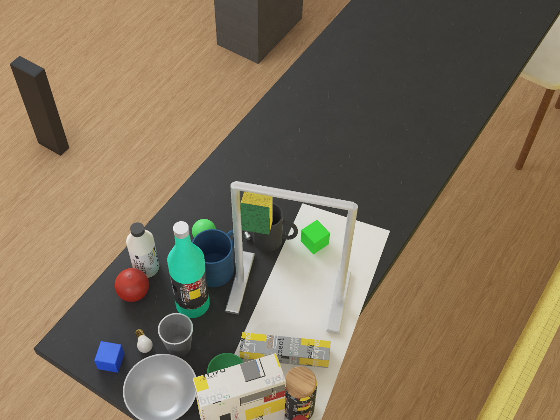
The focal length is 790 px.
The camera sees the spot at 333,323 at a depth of 1.74 meters.
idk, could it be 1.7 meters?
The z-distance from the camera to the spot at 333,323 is 1.74 meters.
